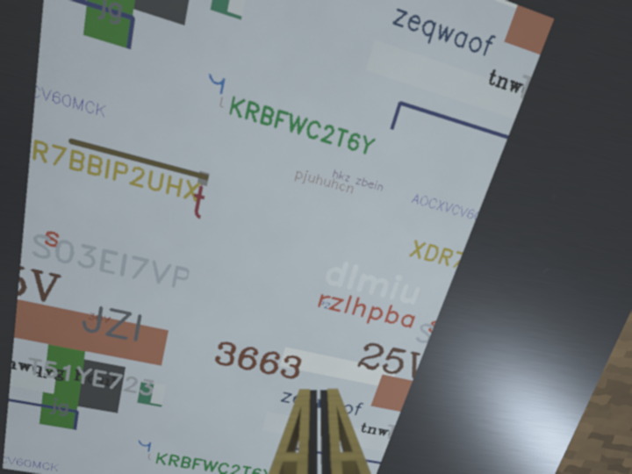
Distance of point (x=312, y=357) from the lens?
19 cm or so.
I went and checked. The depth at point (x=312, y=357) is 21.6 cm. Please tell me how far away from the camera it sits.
21.6 cm.
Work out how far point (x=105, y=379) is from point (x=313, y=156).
I get 18.2 cm.
